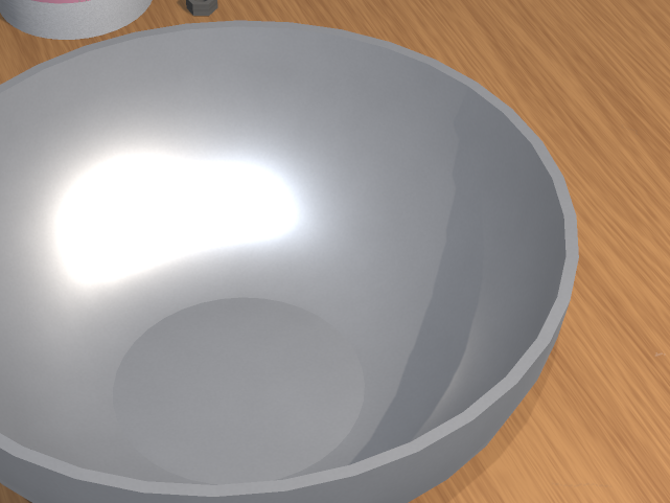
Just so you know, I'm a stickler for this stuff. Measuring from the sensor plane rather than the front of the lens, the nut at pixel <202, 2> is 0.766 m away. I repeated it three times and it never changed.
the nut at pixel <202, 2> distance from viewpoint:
0.766 m
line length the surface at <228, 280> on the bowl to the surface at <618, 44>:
0.242 m
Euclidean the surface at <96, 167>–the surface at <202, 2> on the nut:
0.174 m
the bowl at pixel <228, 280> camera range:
0.625 m
